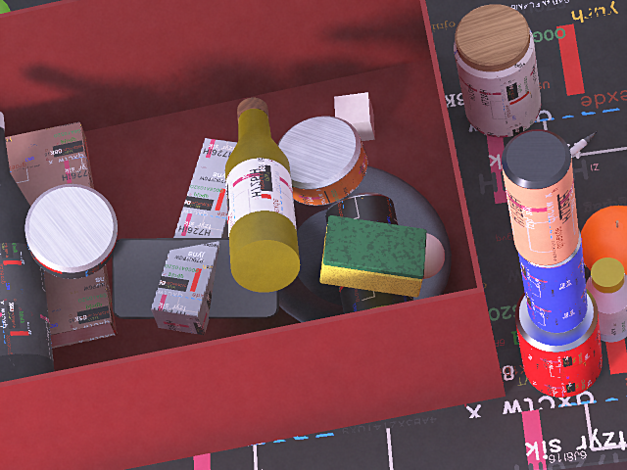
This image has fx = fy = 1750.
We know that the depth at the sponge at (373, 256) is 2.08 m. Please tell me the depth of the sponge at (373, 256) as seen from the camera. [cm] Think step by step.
Distance from the camera: about 208.0 cm (from the question)
There's nothing to calculate: the depth is 208.0 cm.
